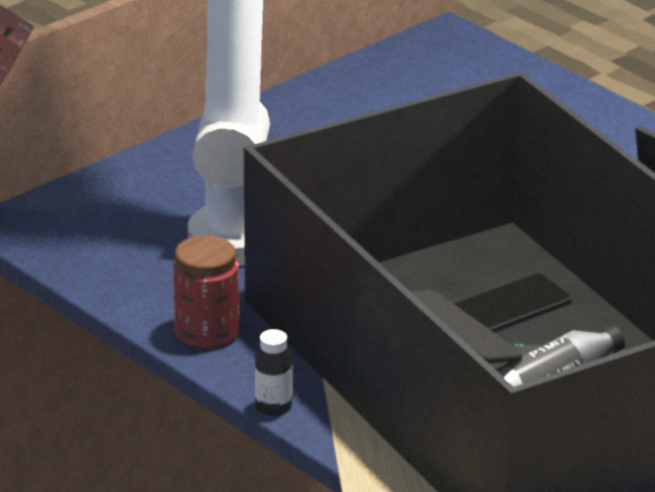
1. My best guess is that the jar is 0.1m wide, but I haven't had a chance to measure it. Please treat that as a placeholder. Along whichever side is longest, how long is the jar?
about 0.14m
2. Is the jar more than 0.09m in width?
no
